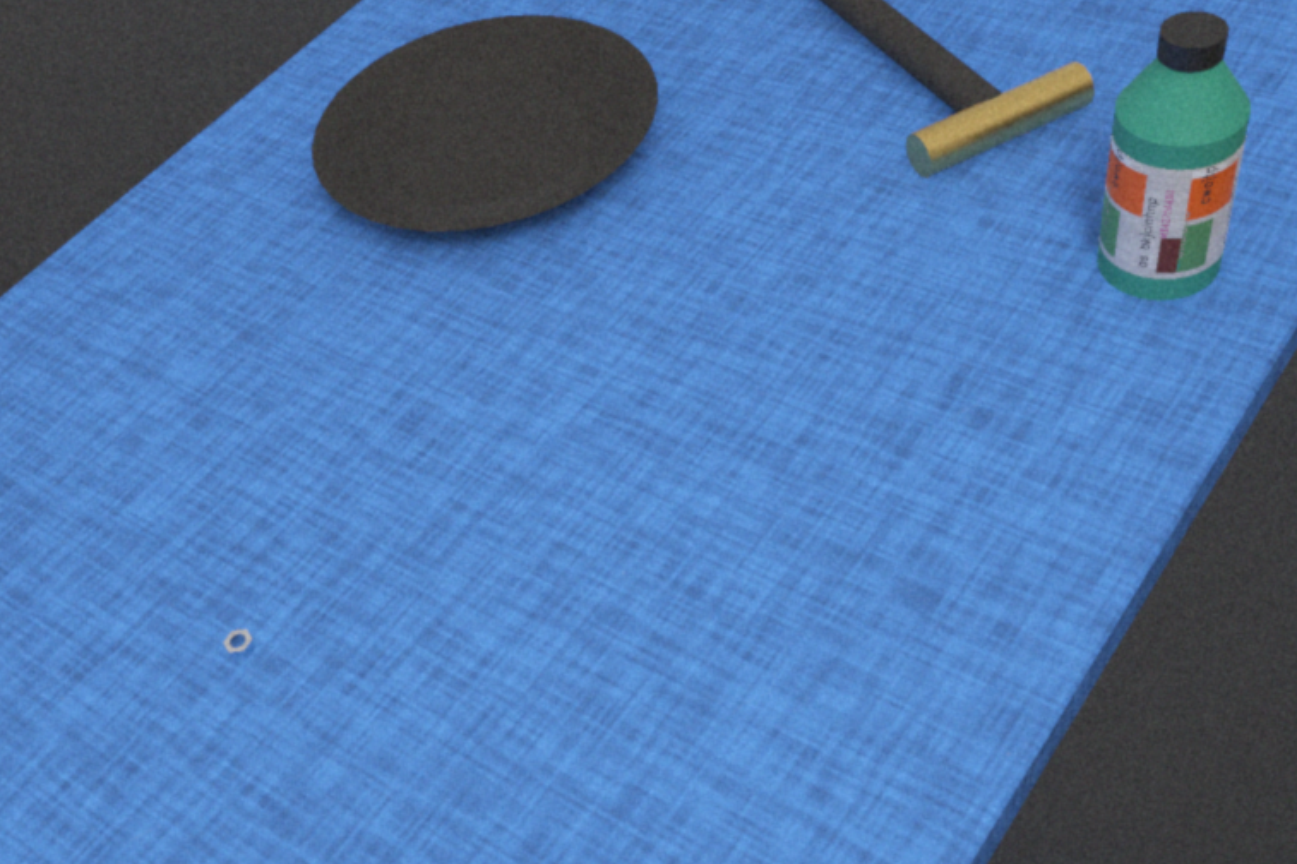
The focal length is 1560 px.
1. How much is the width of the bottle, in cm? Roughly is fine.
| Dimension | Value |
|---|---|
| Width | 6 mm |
It looks closer to 6 centimetres, so I'd double-check that 6 mm.
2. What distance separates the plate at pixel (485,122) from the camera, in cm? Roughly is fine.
101 centimetres.
